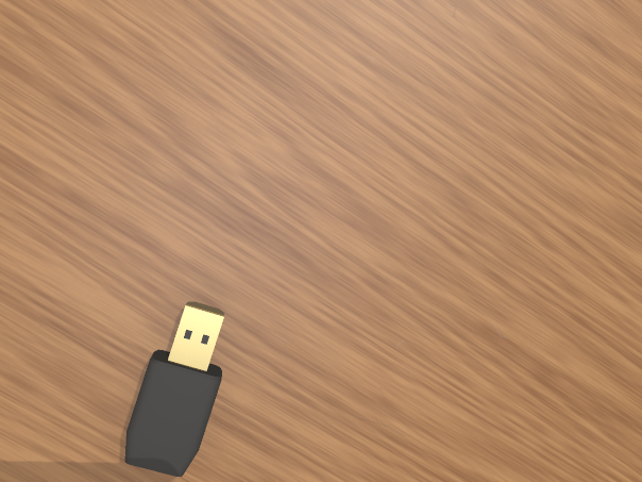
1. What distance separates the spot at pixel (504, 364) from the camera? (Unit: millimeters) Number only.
173
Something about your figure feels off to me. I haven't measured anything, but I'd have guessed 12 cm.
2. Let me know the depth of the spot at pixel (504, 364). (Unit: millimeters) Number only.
173
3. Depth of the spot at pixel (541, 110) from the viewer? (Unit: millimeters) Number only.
171
